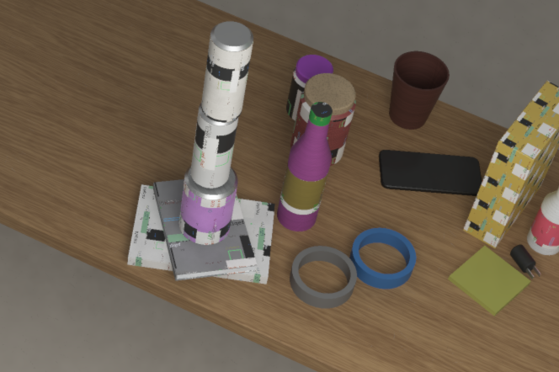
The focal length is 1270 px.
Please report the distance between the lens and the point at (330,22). Approx. 3.2 meters
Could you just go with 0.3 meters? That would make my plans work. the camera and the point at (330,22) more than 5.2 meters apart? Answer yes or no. No
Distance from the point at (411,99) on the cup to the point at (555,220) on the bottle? Approx. 0.3 meters
